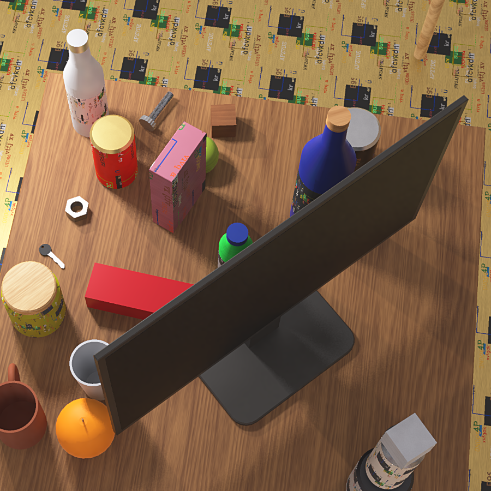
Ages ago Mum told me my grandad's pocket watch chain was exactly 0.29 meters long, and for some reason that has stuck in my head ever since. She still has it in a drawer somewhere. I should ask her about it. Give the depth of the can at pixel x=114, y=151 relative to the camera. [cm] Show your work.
Physical size ≈ 6.4 cm
Opposite edges: (92, 155), (135, 148)
Size in the image = √((135 − 92)² + (155 − 148)²) = 44 px
Focal length ≈ 1080 px
Depth = focal length × physical size / size in the image = 1080 × 6.4 / 44 = 157.1 cm
